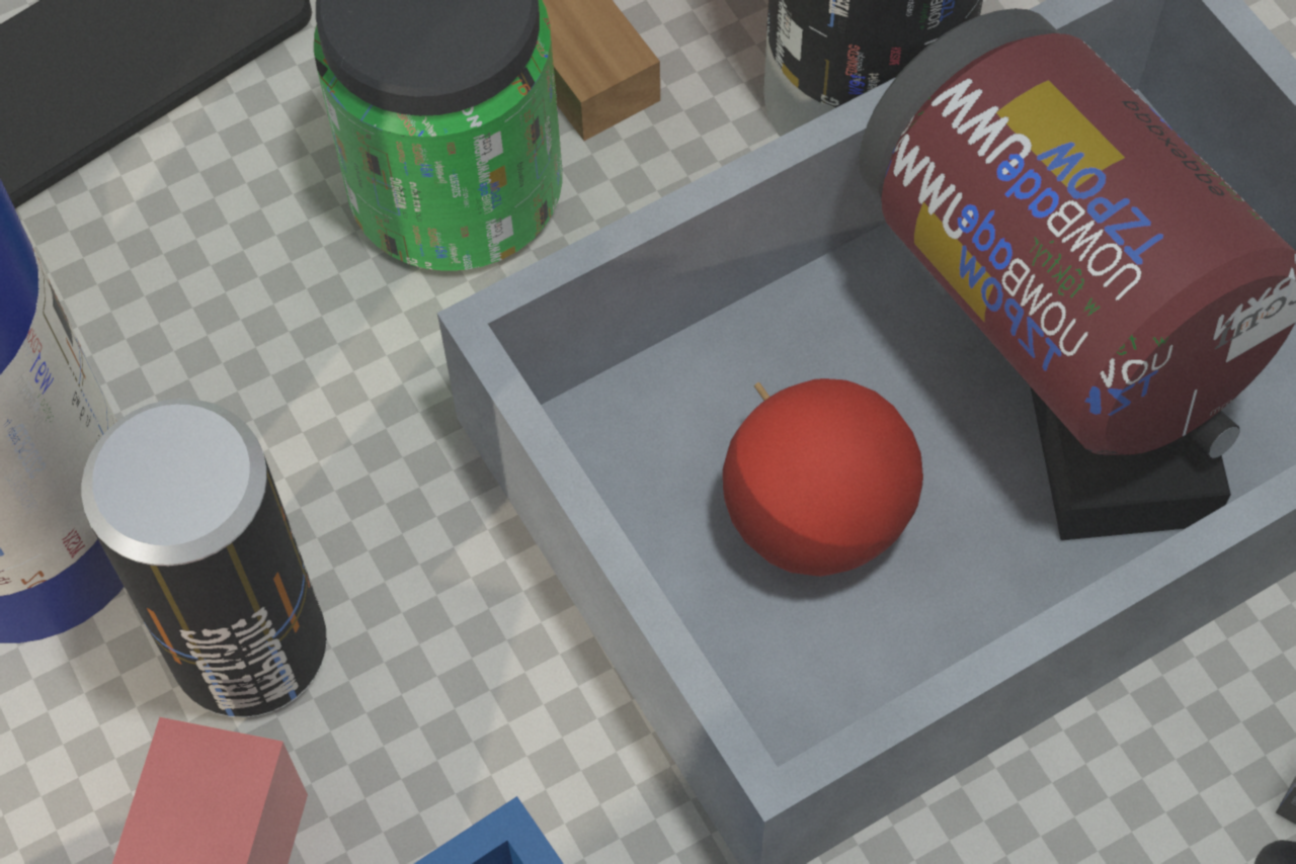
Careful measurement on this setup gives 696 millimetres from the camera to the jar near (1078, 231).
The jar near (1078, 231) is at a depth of 696 millimetres.
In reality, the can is 51 millimetres wide.
